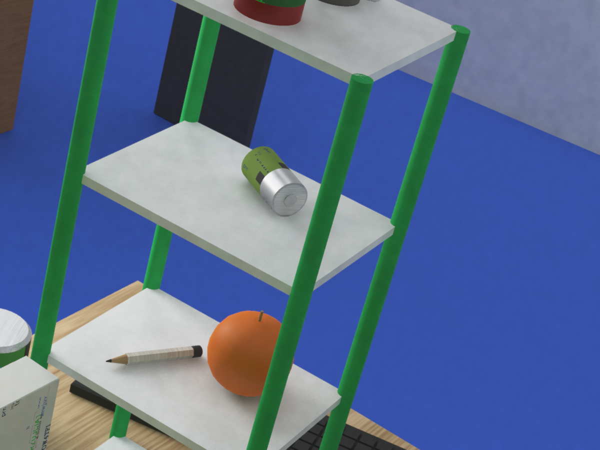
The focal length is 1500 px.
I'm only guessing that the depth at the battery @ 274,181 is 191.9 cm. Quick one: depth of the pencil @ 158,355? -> 133.4 cm
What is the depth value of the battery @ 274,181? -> 123.1 cm
